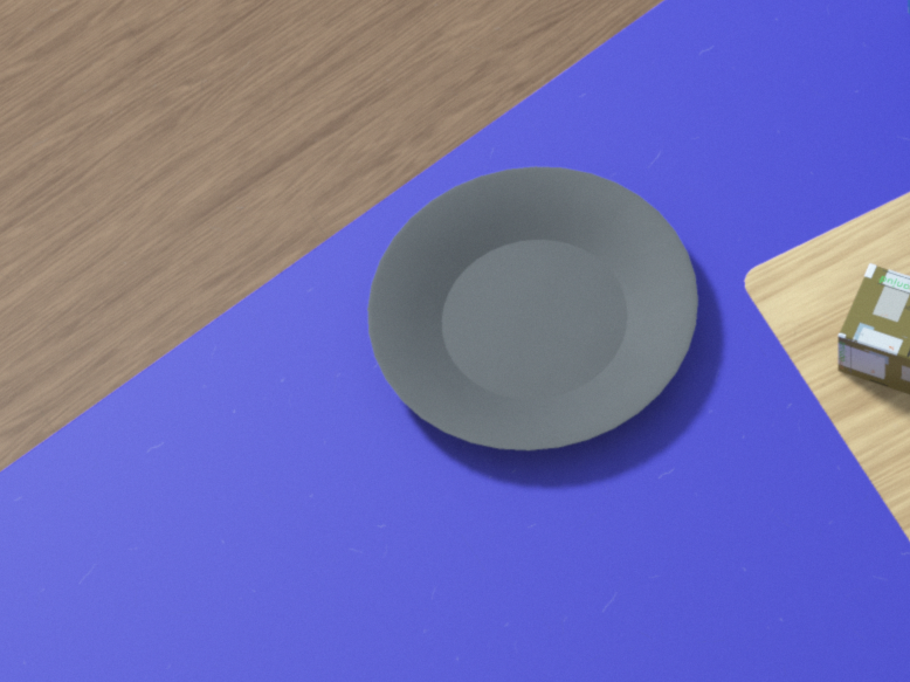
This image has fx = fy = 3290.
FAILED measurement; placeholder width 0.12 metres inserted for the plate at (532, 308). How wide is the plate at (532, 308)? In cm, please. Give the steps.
Distance from the camera ≈ 176.2 cm
Opposite edges: (369, 324), (696, 291)
Apparent size = √((696 - 369)² + (324 - 291)²) = 329 px
True size = distance from the camera · apparent size / focal length = 176.2 · 329 / 3290 = 17.6 cm
